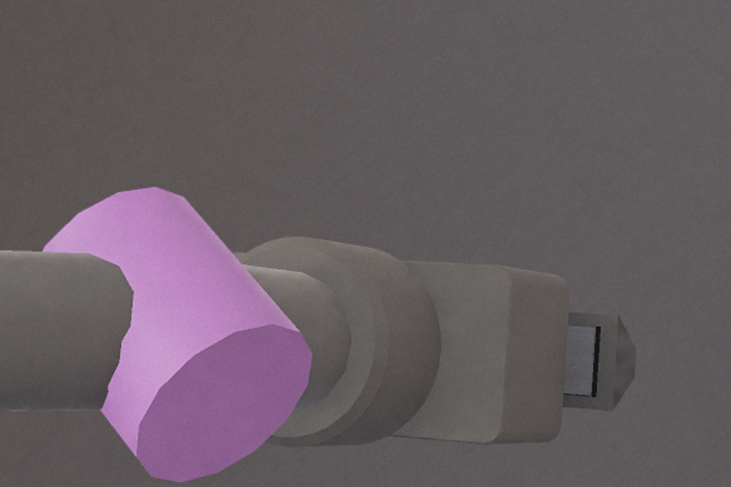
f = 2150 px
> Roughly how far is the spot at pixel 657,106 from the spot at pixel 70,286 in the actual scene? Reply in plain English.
My estimate is 1.653 m.
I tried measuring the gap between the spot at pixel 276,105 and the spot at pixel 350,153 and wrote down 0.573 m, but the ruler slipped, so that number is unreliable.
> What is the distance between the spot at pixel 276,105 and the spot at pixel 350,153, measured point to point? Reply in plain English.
I get 0.103 m.
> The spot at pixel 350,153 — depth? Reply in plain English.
I'd estimate 2.132 m.
